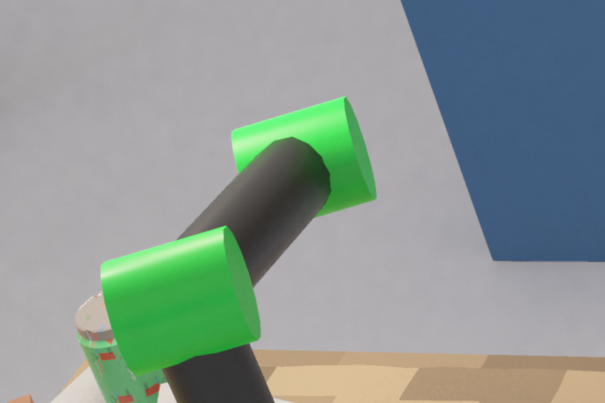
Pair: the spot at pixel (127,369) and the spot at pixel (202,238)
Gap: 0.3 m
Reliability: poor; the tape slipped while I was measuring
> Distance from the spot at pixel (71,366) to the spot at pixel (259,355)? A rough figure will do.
~1.5 m
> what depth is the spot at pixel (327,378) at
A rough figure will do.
~3.7 m
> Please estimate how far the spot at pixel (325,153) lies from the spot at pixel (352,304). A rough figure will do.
~2 m
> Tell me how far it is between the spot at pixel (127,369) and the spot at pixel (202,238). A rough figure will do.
~0.8 m
